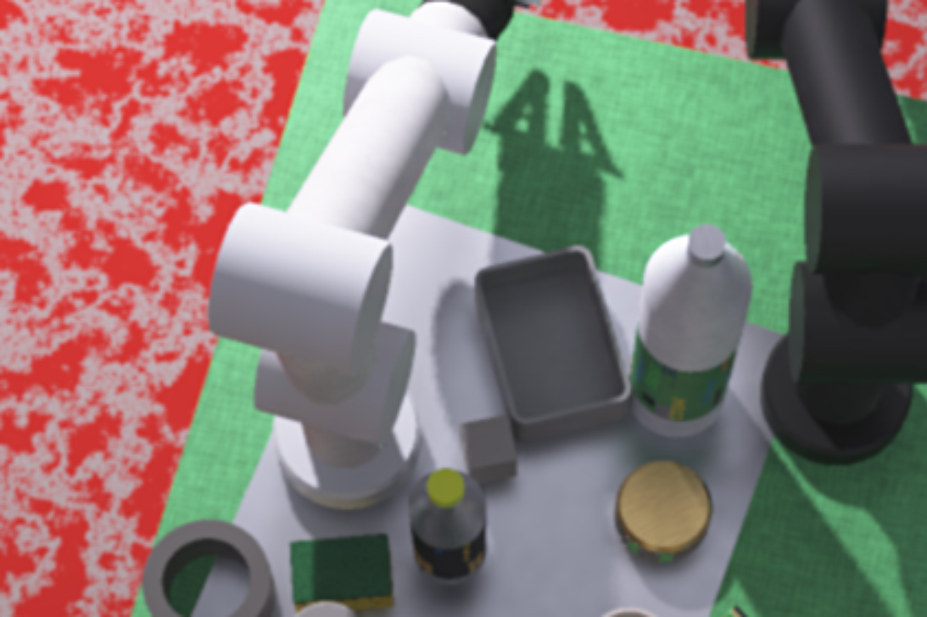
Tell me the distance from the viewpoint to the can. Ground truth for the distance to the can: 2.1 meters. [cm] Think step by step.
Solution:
Distance from the camera ~ 210.0 cm (from the question)
Answer: 210.0 cm
